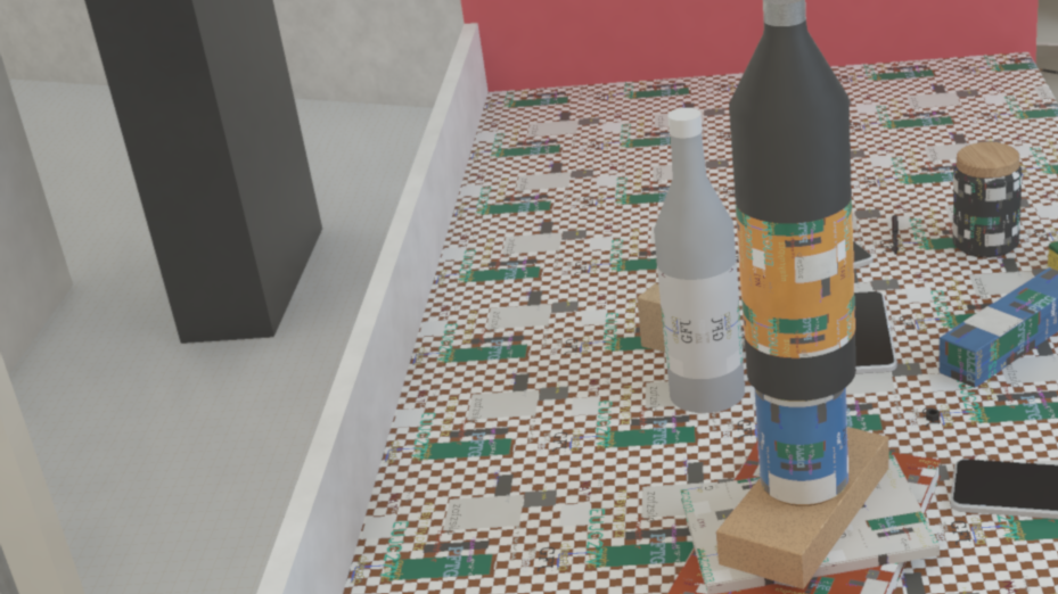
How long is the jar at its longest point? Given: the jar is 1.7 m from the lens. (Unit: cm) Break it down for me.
Distance from the camera = 170.0 cm (from the question)
Endpoints: (987, 142), (987, 257)
Apparent size = 257 - 142 = 115 px
Focal length ≈ 1530 px
Physical size = distance from the camera * apparent size / focal length = 170.0 * 115 / 1530 = 12.8 cm
